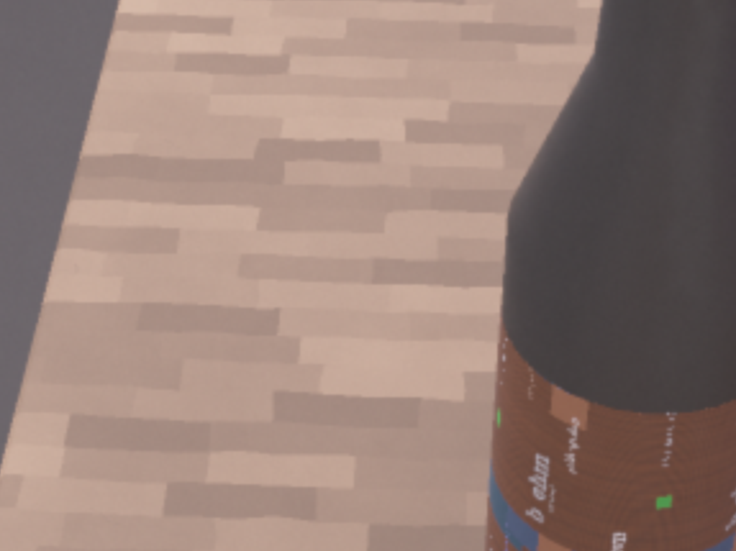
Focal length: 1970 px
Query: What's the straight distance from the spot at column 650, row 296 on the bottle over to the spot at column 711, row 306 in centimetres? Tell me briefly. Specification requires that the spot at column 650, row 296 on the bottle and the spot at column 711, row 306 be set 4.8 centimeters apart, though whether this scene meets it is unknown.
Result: Roughly 1.2 centimeters.
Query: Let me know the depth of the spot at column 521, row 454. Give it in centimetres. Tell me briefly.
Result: Depth: 41.4 centimeters.
